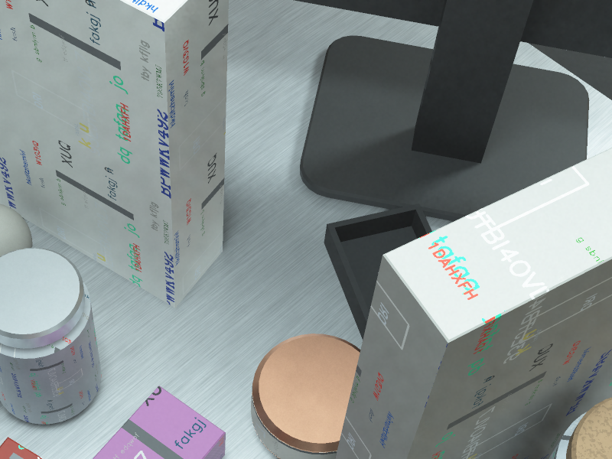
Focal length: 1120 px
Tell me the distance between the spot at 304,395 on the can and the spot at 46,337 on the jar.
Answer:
171mm
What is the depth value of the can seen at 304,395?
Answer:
718mm
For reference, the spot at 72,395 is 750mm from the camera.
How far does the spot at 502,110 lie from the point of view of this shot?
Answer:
961mm
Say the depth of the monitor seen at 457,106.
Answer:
876mm
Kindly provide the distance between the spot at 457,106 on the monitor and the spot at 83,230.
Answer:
301mm
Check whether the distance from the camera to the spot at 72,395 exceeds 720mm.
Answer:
yes
